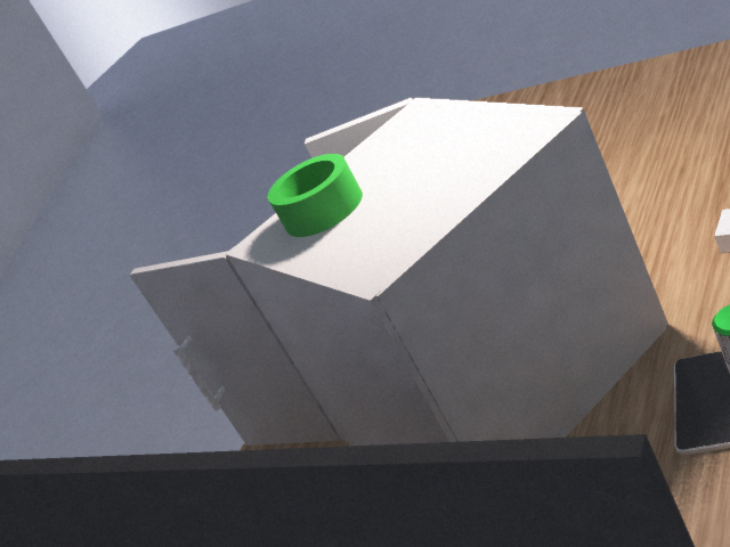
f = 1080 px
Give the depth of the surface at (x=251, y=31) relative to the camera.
6.3 m
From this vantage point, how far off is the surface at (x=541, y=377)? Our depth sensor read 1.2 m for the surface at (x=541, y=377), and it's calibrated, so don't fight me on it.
1.2 m
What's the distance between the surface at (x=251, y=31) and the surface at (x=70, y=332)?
2.7 m
